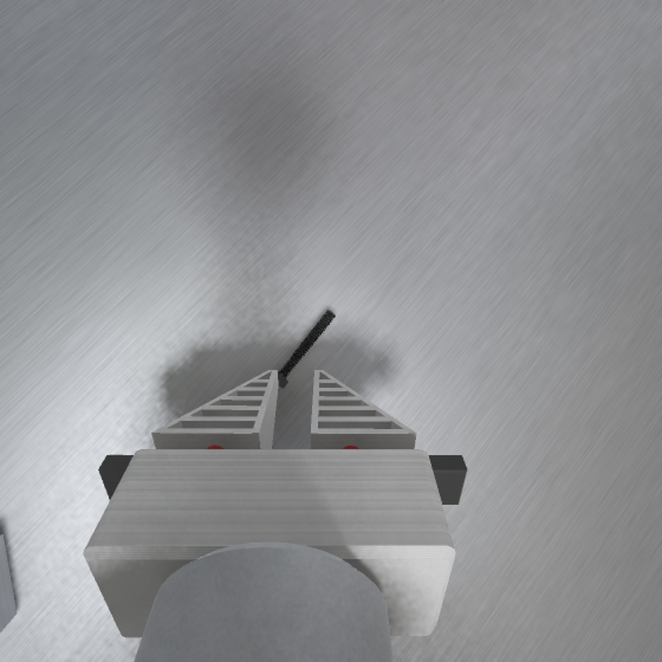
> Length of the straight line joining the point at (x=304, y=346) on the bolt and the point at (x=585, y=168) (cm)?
18 centimeters
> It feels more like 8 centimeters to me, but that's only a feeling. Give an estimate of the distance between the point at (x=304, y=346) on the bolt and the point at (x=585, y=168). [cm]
18 centimeters
